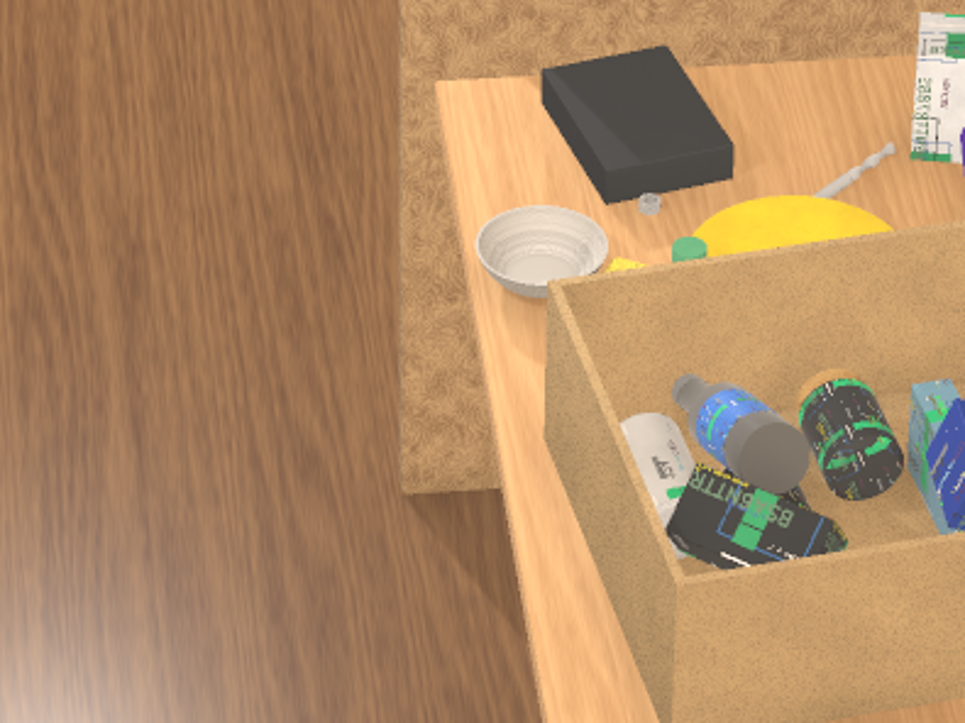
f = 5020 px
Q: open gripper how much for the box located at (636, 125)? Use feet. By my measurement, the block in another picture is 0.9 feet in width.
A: 0.4
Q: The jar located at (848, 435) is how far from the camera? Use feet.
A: 13.8
